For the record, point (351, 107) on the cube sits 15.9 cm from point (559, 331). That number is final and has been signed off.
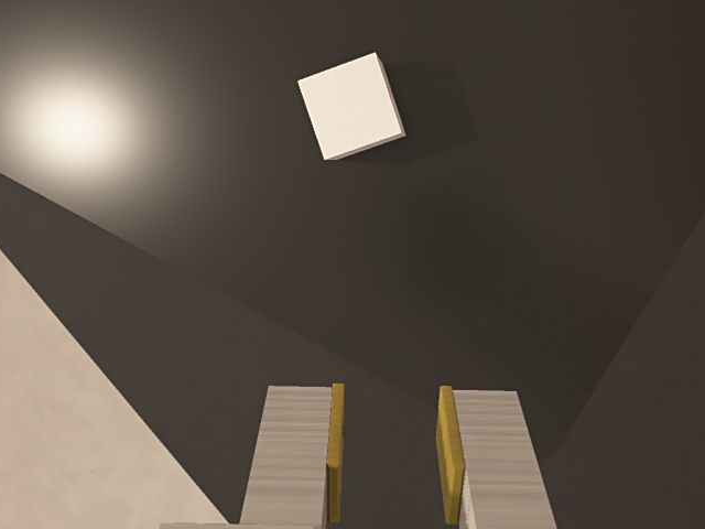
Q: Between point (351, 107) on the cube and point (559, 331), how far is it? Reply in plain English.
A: That's given as 15.9 cm.
